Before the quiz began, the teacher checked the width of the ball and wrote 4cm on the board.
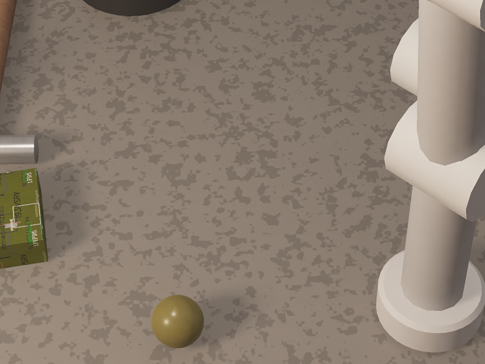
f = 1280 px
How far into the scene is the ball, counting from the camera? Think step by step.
True size = 4.0 cm (your figure)
Endpoints: (151, 321), (203, 321)
Apparent size = 203 - 151 = 52 px
Depth = focal length * true size / apparent size = 1280 * 4.0 / 52 = 98.5 cm
